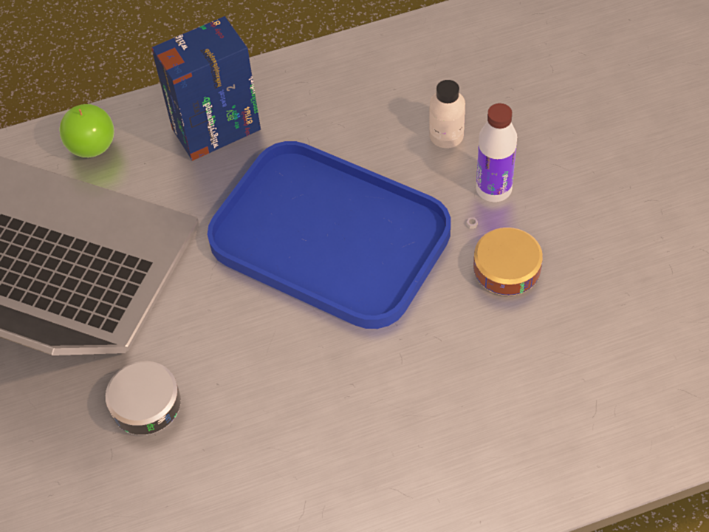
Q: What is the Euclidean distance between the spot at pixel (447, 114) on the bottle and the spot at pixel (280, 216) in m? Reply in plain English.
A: The distance from the spot at pixel (447, 114) on the bottle to the spot at pixel (280, 216) is 0.26 m.
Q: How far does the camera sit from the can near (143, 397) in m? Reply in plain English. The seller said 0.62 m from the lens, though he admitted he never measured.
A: The camera sees the can near (143, 397) at a depth of 1.49 m.
